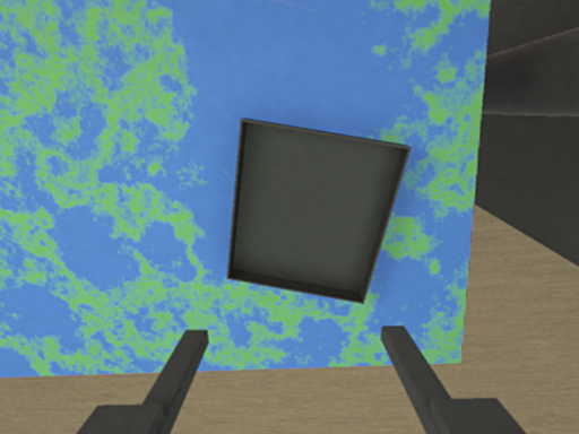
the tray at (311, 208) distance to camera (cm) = 33
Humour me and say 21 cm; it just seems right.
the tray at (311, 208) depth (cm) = 33
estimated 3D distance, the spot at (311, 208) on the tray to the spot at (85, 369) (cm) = 46
